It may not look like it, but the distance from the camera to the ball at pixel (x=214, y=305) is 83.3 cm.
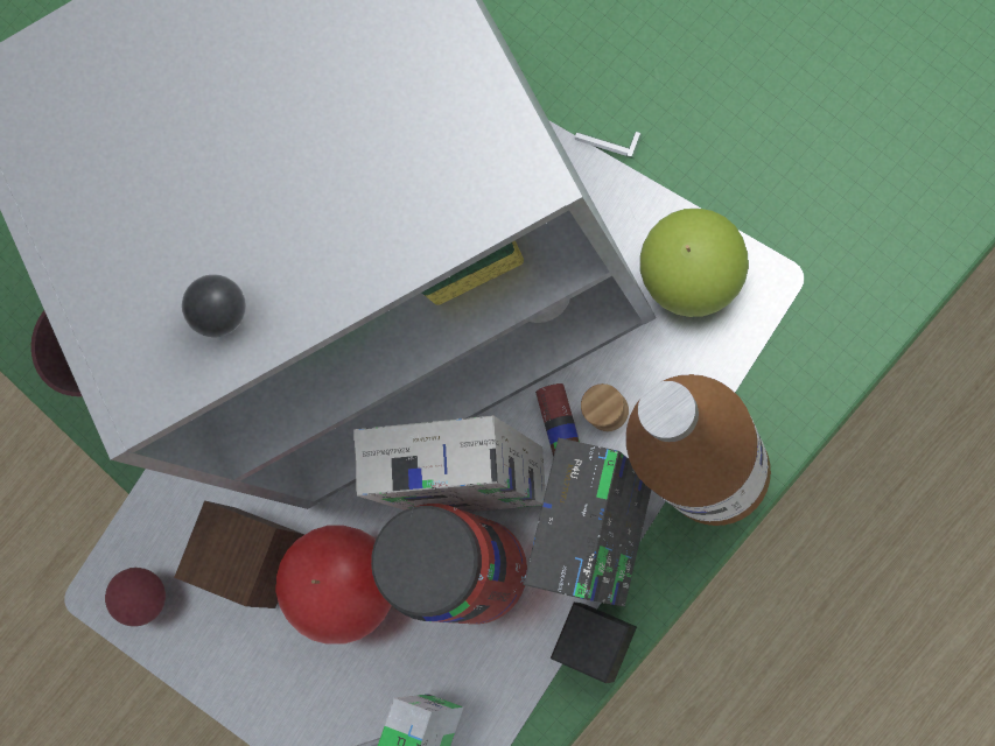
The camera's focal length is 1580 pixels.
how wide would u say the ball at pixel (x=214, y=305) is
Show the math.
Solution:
Distance from the camera = 83.3 cm, as given
Edges: (182, 305), (245, 305)
Span in pixels = 245 − 182 = 63 px
Real span = distance from the camera × span in pixels / focal length = 83.3 × 63 / 1580 = 3.3 cm
